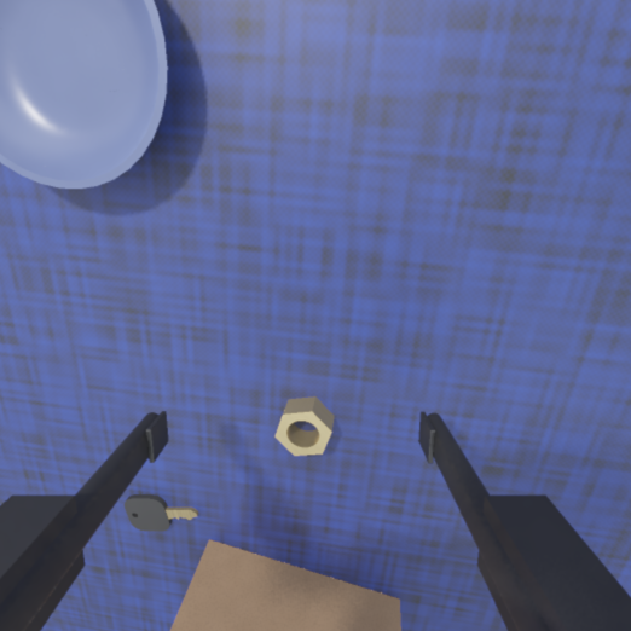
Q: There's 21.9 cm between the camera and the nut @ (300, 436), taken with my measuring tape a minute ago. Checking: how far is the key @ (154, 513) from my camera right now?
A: 26 cm
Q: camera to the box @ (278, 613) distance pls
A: 23.7 cm
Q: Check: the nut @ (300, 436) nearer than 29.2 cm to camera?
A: Yes
